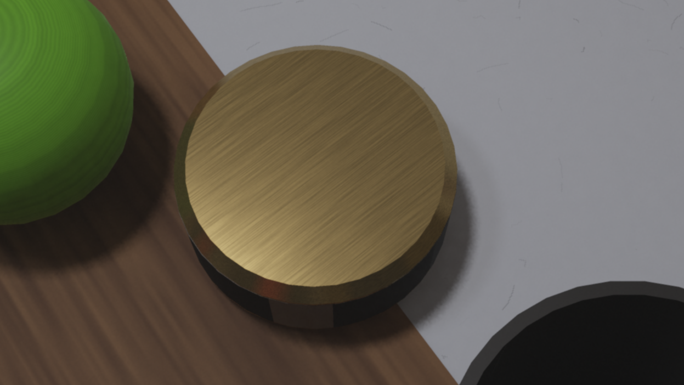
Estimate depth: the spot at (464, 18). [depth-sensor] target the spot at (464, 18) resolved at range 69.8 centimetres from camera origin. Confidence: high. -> 69.8 centimetres from the camera.
